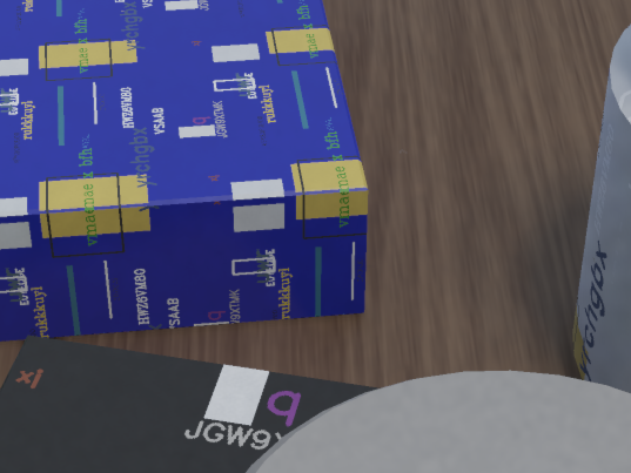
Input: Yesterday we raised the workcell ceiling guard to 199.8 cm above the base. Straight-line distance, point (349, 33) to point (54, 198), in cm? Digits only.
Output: 15
